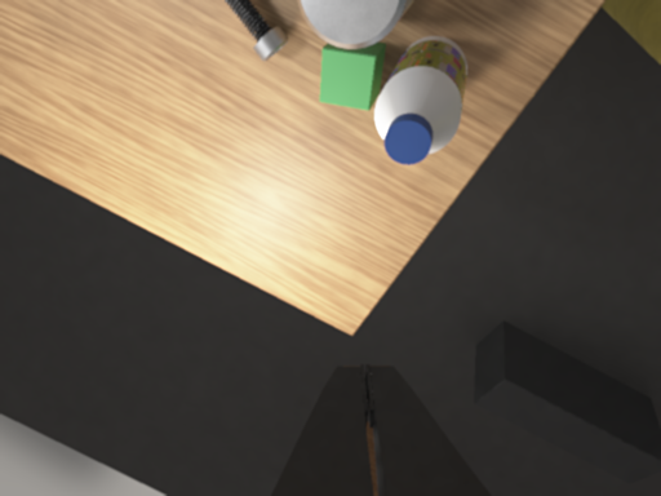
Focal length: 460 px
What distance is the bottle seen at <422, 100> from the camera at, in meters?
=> 0.299 metres
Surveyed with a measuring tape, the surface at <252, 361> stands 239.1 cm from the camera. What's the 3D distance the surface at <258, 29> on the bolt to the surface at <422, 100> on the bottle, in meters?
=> 0.191 metres
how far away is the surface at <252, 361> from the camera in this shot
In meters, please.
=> 2.391 metres
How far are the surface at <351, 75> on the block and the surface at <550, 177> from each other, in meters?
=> 1.204 metres
